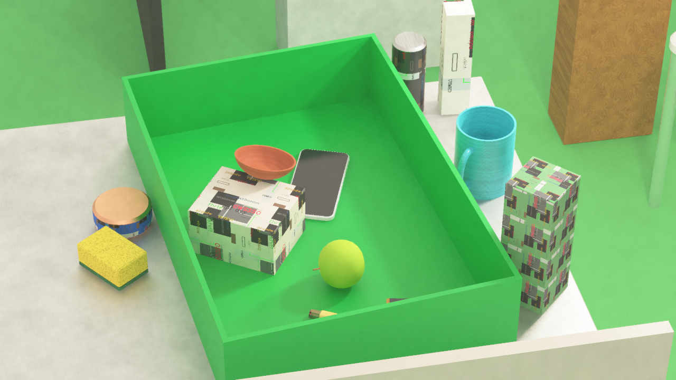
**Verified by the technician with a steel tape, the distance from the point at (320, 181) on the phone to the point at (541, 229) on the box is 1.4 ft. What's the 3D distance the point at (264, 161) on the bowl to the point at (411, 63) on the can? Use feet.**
1 ft

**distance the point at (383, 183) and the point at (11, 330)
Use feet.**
2 ft

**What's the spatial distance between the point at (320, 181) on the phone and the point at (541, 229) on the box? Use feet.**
1.4 ft

